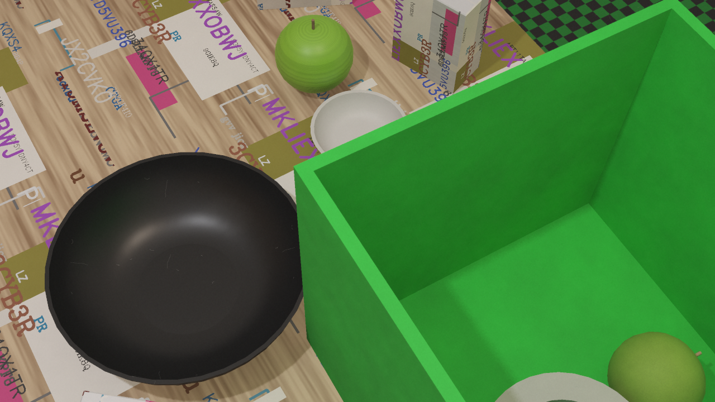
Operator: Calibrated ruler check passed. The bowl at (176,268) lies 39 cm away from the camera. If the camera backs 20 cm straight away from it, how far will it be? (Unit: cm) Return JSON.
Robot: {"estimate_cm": 59}
